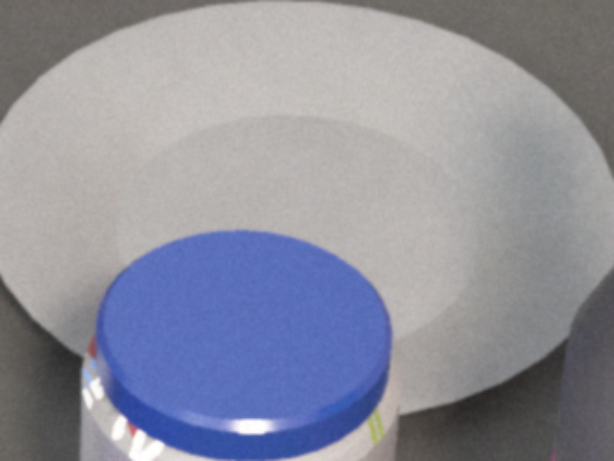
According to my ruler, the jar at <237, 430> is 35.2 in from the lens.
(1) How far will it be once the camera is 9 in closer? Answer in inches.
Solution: 26.2 in
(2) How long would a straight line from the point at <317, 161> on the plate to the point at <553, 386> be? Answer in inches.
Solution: ~4.3 in
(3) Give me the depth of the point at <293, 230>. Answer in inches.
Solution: ~44.2 in
